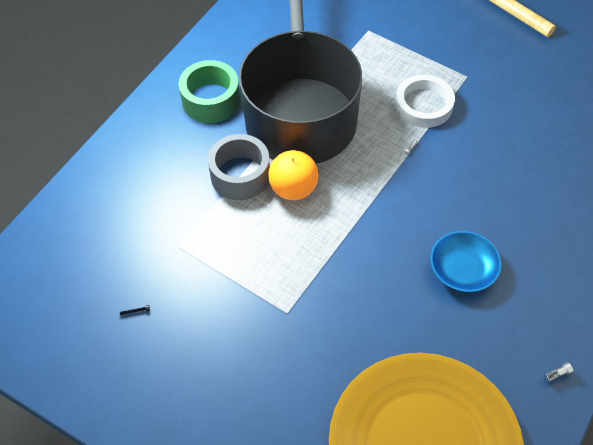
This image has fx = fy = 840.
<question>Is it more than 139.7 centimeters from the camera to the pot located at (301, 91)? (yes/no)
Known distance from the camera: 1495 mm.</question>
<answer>Yes.</answer>
